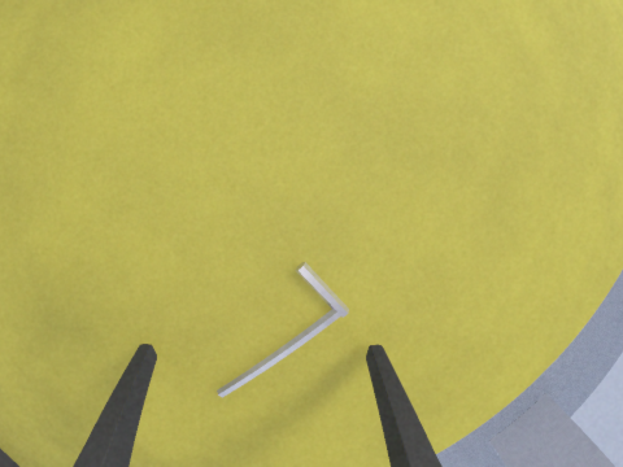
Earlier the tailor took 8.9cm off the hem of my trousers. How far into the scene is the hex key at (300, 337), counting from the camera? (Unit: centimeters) 10
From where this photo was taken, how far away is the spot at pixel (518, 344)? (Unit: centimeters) 12.7
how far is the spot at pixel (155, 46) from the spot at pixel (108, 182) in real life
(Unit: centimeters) 5.3
